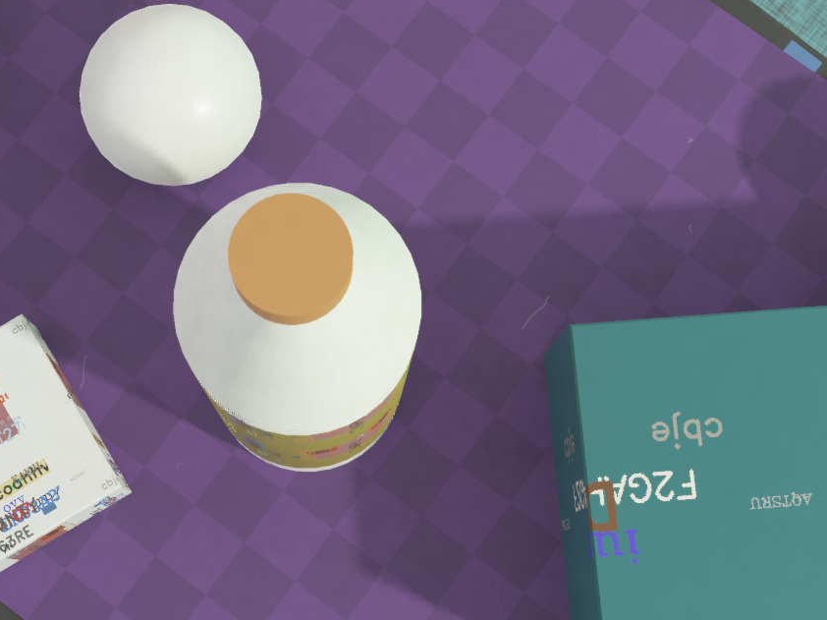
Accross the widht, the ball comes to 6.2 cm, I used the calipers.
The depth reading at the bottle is 39.9 cm.
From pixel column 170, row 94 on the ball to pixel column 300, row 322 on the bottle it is 17.9 cm.
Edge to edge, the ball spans 6.2 cm.
